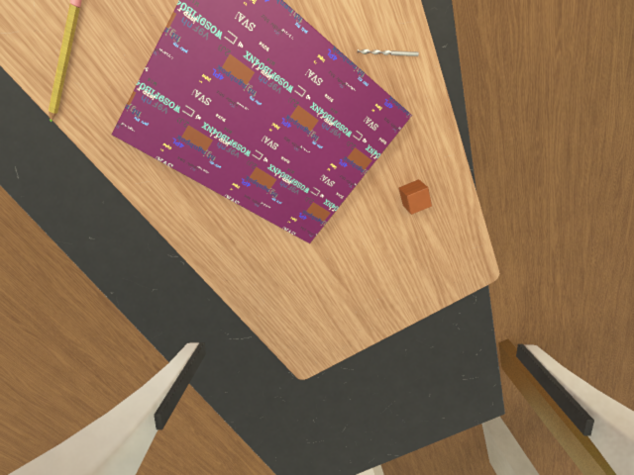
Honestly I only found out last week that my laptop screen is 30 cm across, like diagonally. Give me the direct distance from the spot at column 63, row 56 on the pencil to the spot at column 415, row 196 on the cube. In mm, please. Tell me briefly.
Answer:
approx 384 mm
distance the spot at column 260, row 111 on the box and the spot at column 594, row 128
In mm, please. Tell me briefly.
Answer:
My estimate is 1509 mm.
